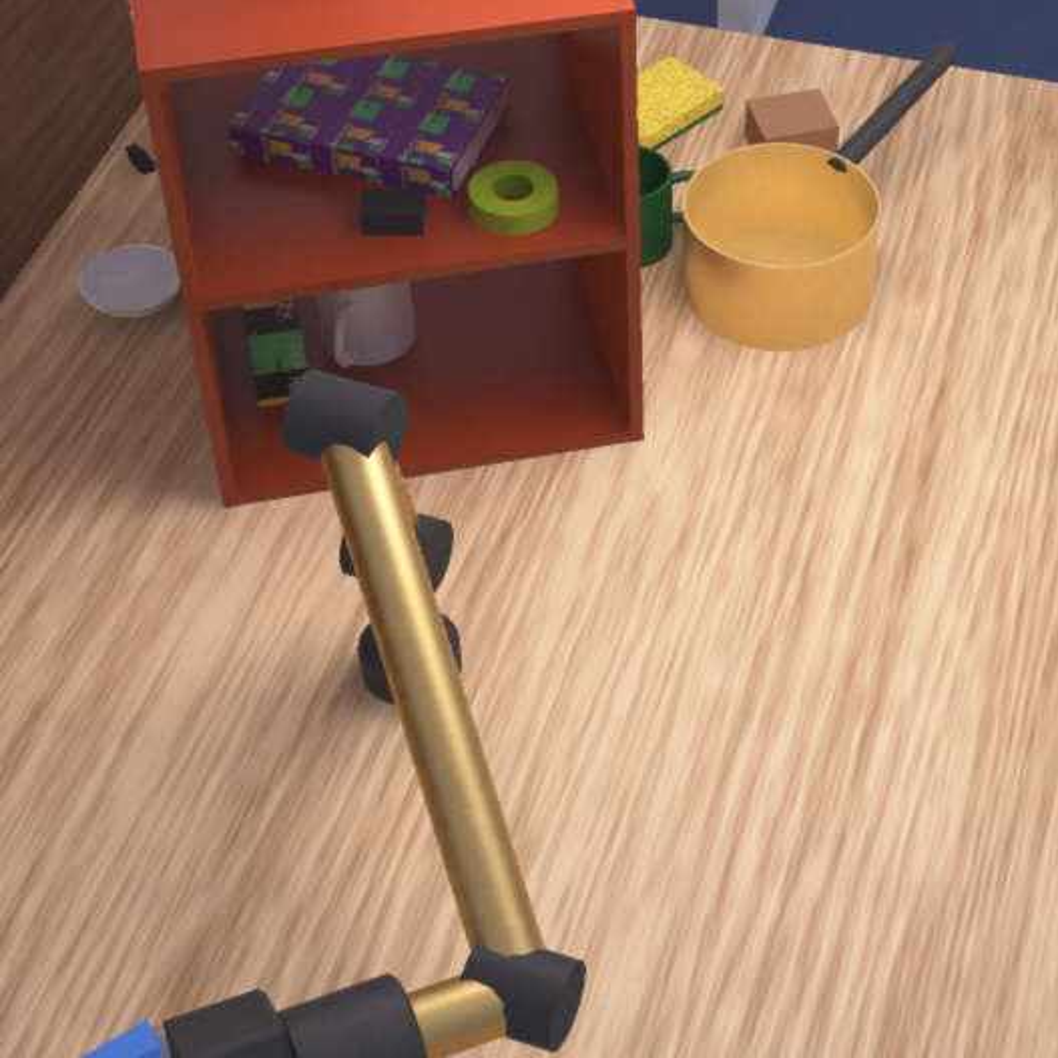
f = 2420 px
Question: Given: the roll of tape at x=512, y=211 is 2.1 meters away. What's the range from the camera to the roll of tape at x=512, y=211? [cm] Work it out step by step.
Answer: Distance from the camera = 210.0 cm (as stated)
Answer: 210.0 cm
